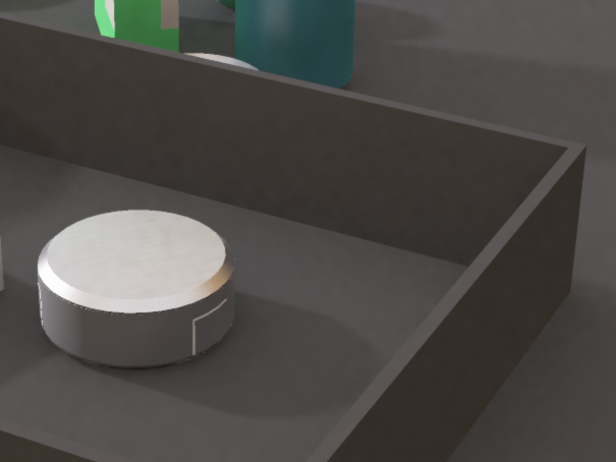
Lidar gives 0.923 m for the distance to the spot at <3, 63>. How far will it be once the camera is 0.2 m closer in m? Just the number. 0.723
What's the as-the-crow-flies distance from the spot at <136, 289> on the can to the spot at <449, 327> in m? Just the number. 0.141
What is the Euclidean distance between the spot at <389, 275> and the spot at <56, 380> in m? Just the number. 0.165
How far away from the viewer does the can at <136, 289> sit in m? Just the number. 0.764
